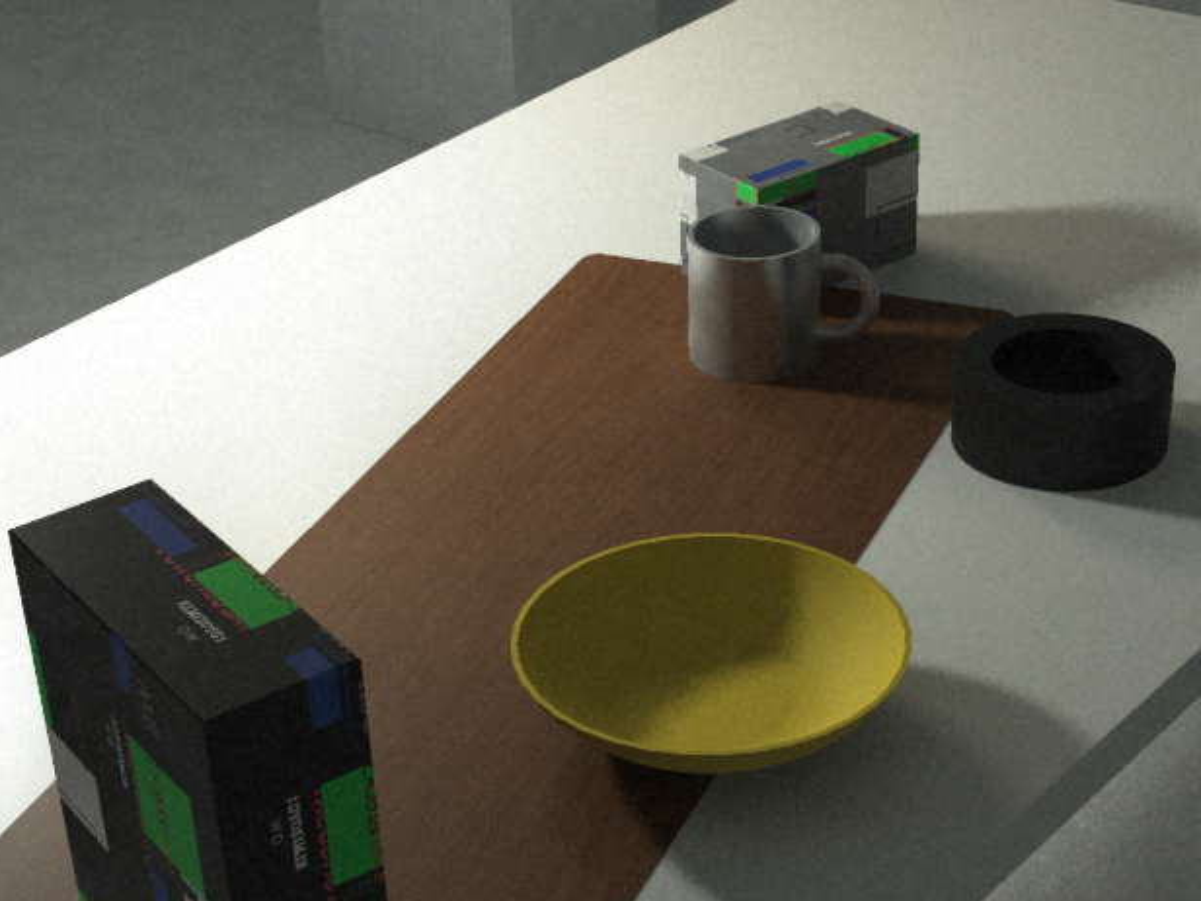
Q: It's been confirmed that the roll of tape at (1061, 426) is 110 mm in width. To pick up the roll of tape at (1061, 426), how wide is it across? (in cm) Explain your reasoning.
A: True size = 11.0 cm (given)
Answer: 11.0 cm
